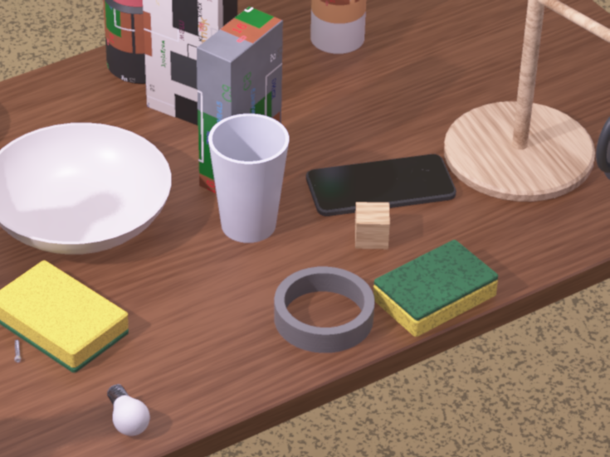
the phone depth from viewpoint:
206 cm
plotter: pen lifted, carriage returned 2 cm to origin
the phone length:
14 cm
